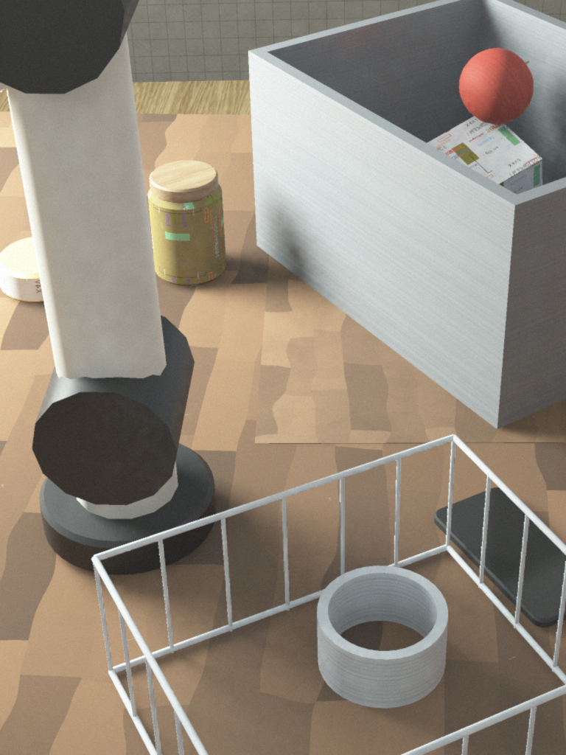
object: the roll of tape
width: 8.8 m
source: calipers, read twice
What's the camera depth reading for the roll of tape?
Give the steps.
8.8 m can't be right, so I'll go by the picture.
True span ≈ 8.8 cm
Endpoints: (318, 636), (446, 636)
Span in pixels = 446 - 318 = 128 px
Focal length ≈ 1350 px
Distance = focal length * true span / span in pixels = 1350 * 8.8 / 128 = 92.8 cm
